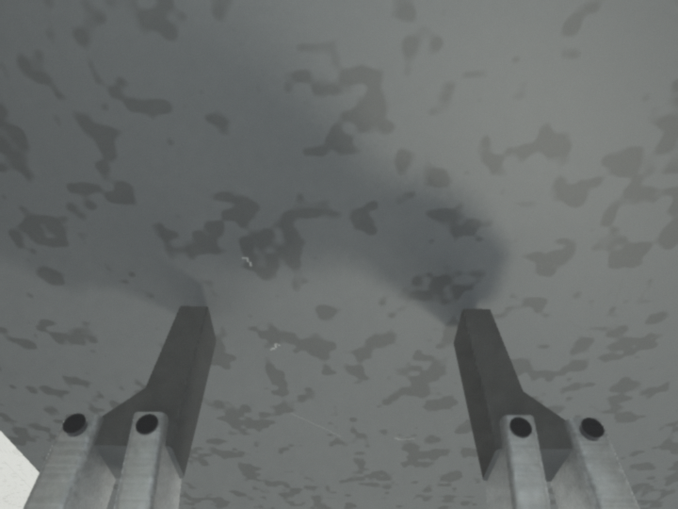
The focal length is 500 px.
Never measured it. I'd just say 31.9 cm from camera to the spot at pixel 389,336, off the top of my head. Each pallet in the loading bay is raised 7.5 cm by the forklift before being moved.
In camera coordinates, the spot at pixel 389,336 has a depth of 15 cm.
